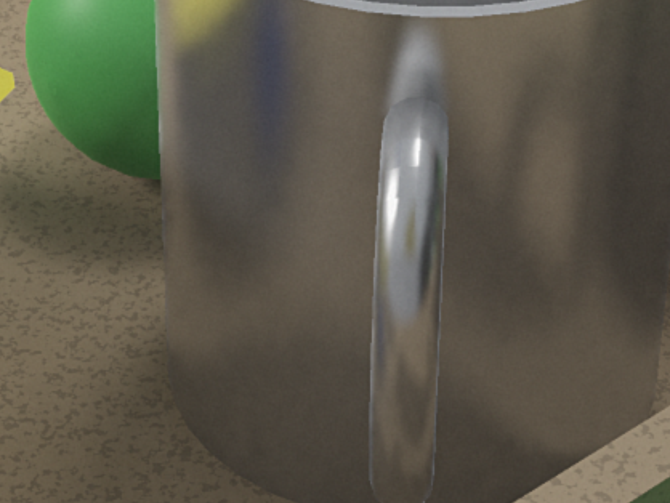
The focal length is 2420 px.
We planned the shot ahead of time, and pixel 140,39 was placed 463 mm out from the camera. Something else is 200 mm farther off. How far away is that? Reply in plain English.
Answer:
Going by the figure you gave, it's 663 mm.
